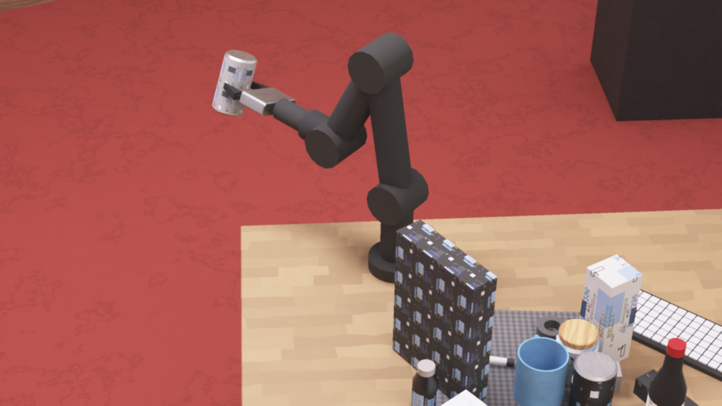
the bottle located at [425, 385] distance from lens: 2.26 m
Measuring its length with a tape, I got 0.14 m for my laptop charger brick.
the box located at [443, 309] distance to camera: 2.27 m
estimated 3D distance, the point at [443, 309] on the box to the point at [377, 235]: 0.5 m
